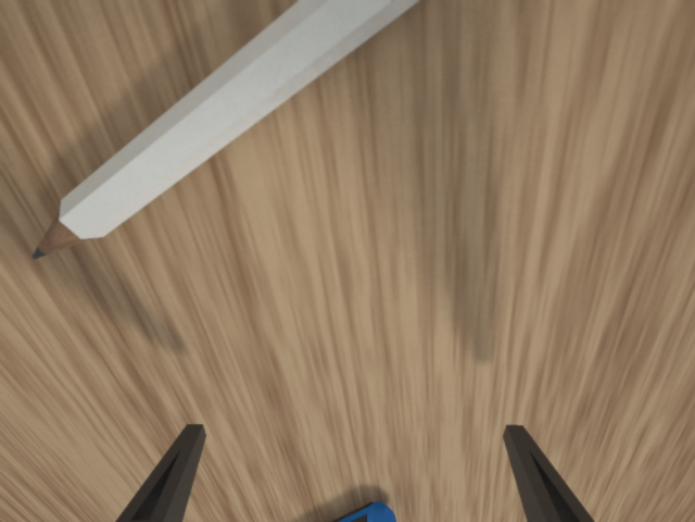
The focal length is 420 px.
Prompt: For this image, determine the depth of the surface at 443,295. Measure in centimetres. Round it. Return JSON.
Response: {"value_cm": 9}

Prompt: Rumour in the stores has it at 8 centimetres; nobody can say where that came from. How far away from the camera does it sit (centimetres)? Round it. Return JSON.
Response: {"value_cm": 9}

